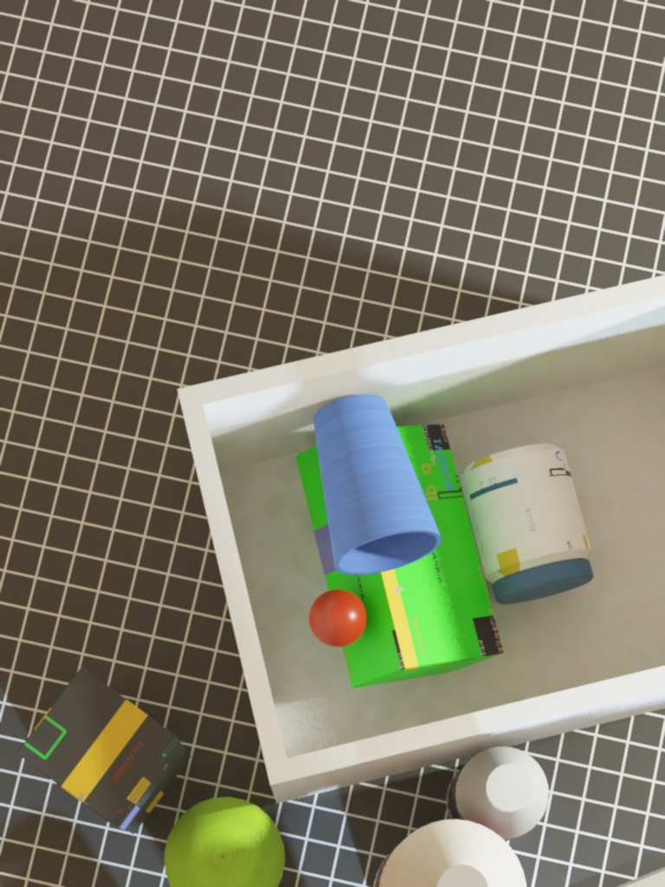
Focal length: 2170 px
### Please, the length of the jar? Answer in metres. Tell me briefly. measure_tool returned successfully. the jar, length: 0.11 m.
0.11 m.

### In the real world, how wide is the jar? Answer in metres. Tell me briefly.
0.08 m

